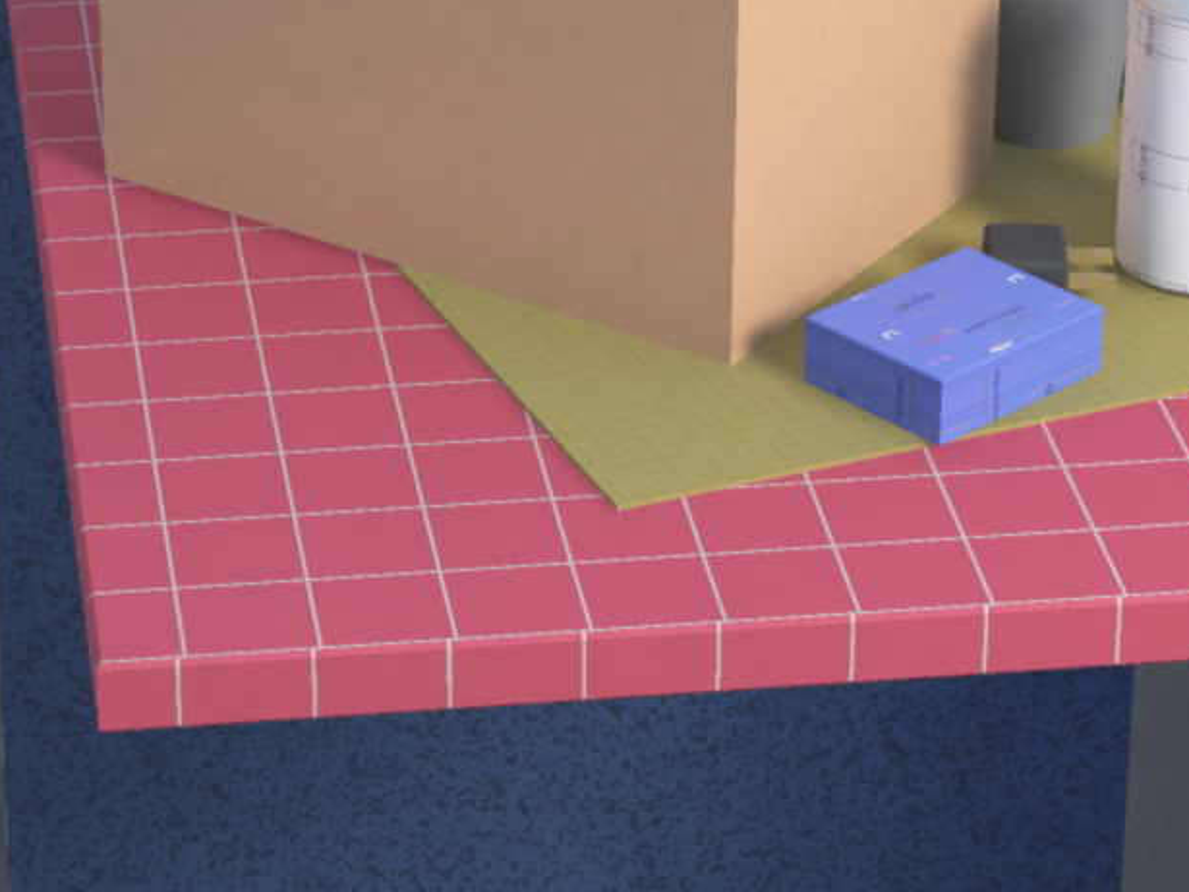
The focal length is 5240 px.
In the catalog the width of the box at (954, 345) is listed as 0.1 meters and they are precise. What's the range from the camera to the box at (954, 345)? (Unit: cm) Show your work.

Real span = 10.0 cm (as stated)
Opposite edges: (839, 396), (1071, 294)
Span in the image = √((1071 − 839)² + (396 − 294)²) = 253 px
Distance from the camera = focal length × real span ÷ span in the image = 5240 × 10.0 ÷ 253 = 207.1 cm
